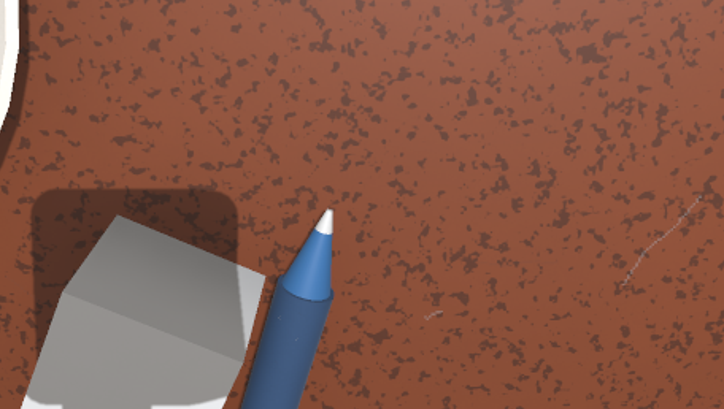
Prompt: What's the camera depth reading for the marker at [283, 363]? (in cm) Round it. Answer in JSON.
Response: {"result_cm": 25}

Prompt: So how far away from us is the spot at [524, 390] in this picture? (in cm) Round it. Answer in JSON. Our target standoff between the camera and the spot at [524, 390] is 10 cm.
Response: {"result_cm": 27}

